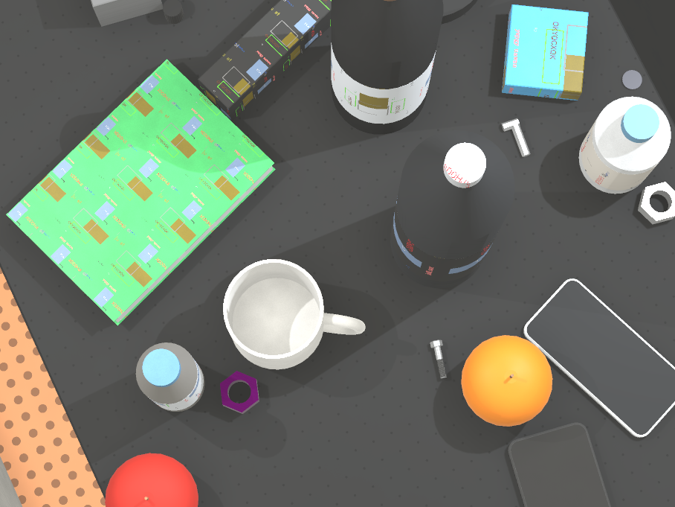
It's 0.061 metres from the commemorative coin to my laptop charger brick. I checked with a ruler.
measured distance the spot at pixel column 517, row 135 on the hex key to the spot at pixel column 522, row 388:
0.24 metres.
